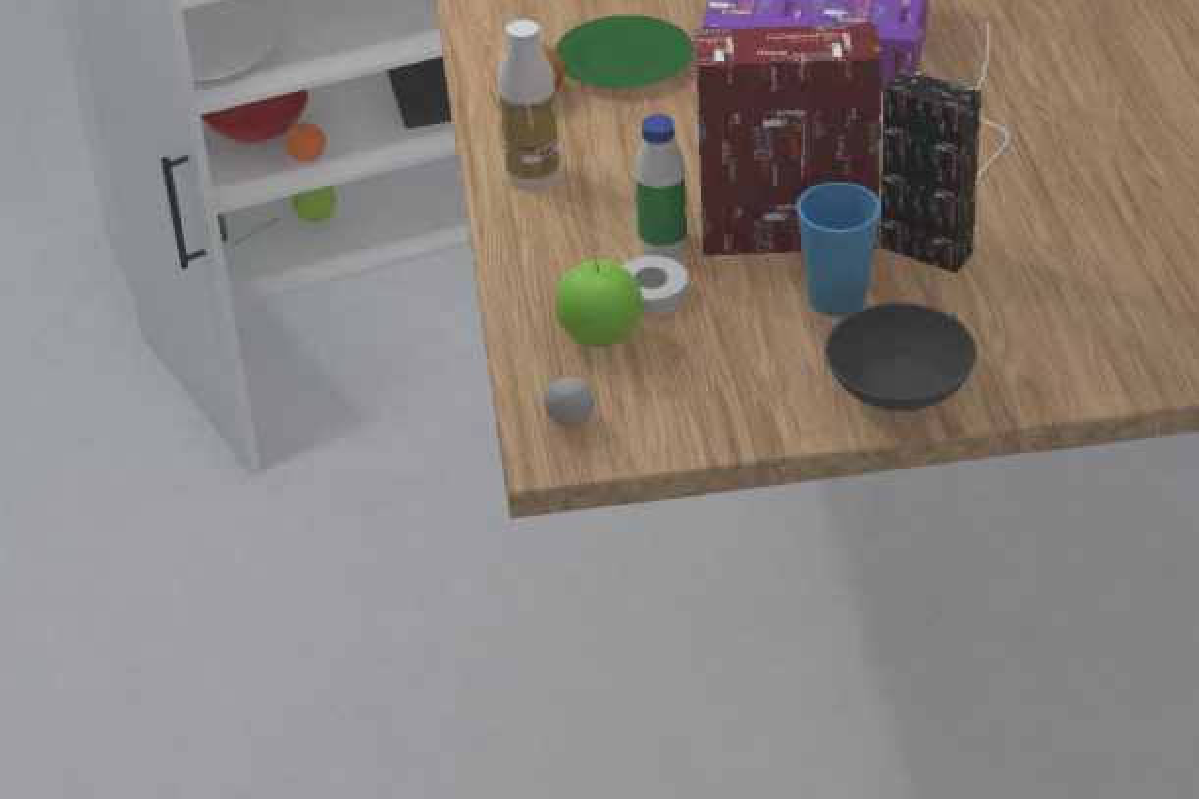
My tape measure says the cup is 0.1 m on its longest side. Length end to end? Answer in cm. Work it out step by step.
Real size = 10.0 cm (from the question)
Answer: 10.0 cm
